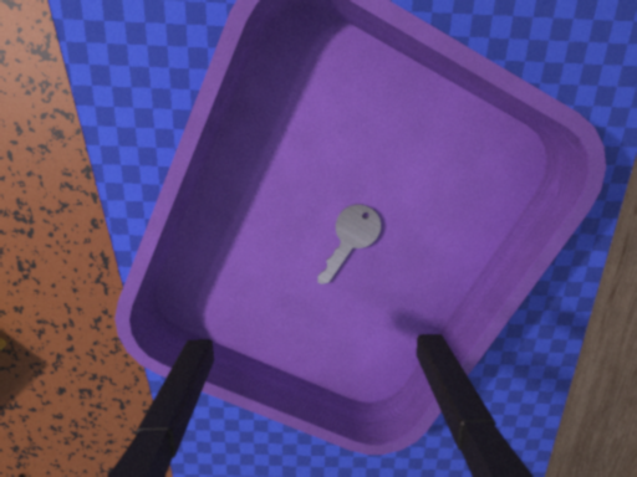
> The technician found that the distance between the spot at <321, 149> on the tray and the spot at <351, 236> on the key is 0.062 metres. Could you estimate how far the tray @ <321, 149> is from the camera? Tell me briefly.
The scene depth at the tray @ <321, 149> is 0.256 metres.
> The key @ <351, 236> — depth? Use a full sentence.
The key @ <351, 236> has a depth from the camera of 0.27 metres.
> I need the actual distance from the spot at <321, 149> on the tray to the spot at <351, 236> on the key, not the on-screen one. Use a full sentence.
A string stretched from the spot at <321, 149> on the tray to the spot at <351, 236> on the key would measure 0.062 metres.
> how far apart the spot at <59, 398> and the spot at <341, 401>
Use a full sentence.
The straight-line distance between the spot at <59, 398> and the spot at <341, 401> is 0.23 metres.
